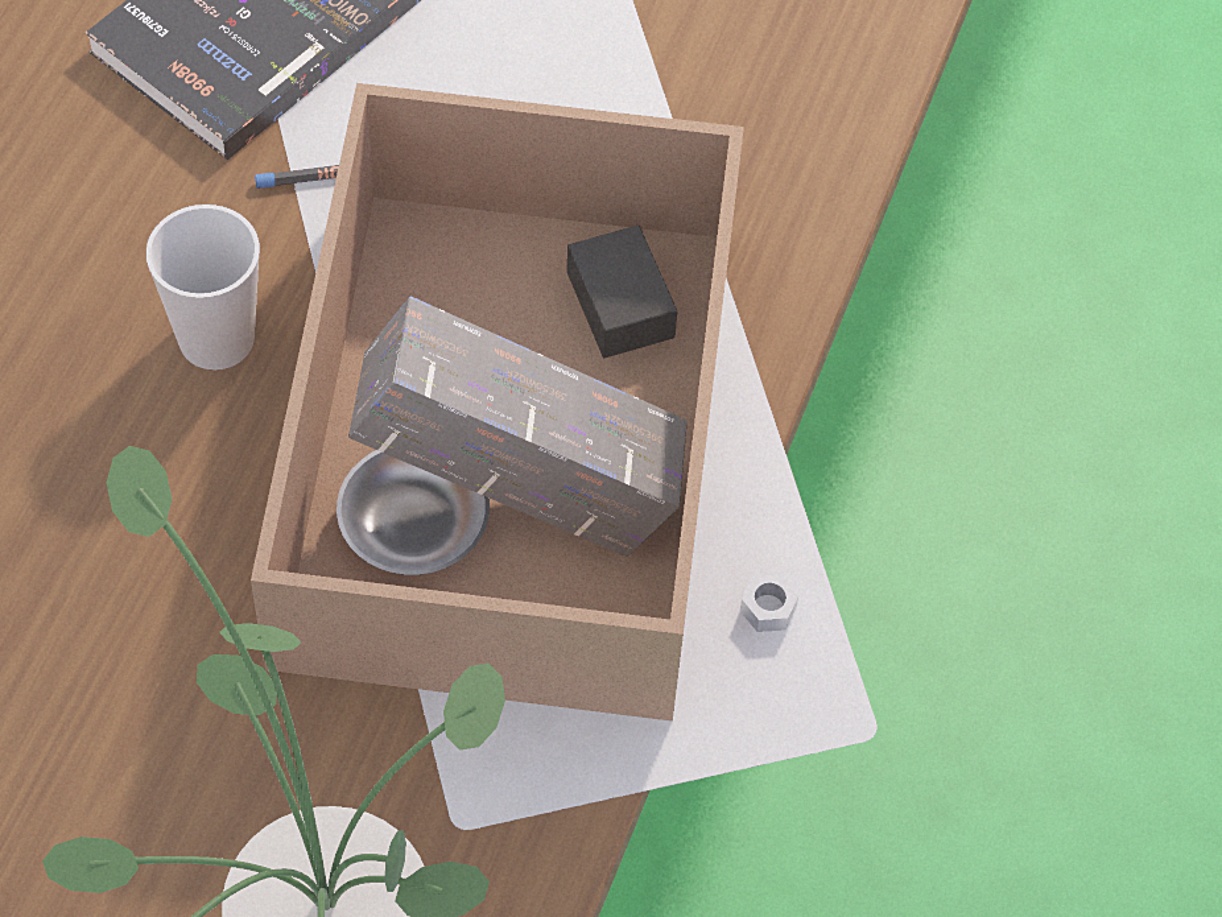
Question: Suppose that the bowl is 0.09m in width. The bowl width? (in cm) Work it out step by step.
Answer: True size ≈ 9.0 cm (as stated)
Answer: 9.0 cm
